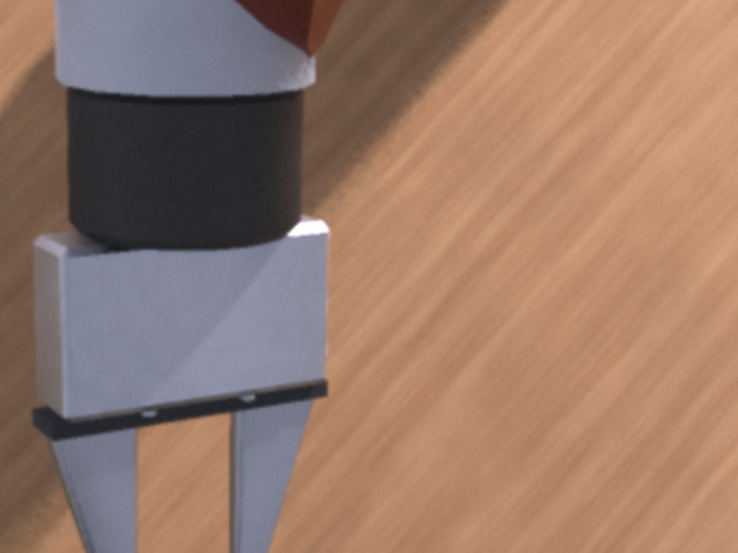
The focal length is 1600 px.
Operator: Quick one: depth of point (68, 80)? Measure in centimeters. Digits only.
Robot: 45.1
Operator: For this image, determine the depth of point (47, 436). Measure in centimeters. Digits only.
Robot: 46.7
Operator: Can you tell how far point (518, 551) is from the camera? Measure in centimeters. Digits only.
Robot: 78.5
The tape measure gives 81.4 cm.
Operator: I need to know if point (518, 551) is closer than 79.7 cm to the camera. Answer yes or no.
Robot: No
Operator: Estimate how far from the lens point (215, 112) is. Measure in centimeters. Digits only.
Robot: 45.7
